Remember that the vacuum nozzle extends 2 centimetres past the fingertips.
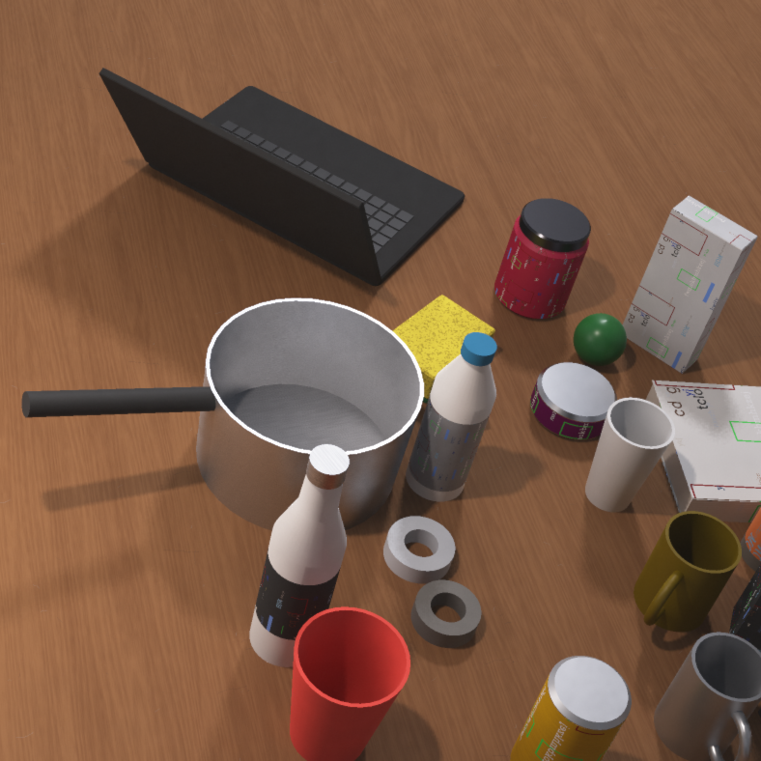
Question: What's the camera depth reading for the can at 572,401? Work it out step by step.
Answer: Real size: about 7.7 cm
Edge pixels: (536, 383), (606, 416)
Apparent size = sqrt((606 - 536)^2 + (416 - 383)^2) = 77 px
Focal length: about 1420 px
Distance from the camera = focal length * real size / apparent size = 1420 * 7.7 / 77 = 142.0 cm
